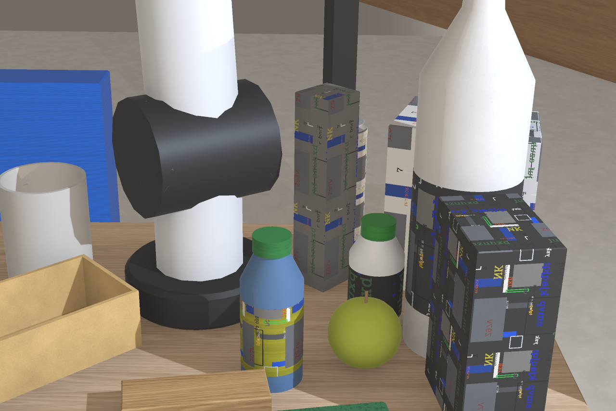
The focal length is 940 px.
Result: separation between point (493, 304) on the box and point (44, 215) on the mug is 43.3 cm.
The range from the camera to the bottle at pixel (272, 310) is 76.3 cm.
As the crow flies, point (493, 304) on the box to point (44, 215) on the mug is 43.3 cm.
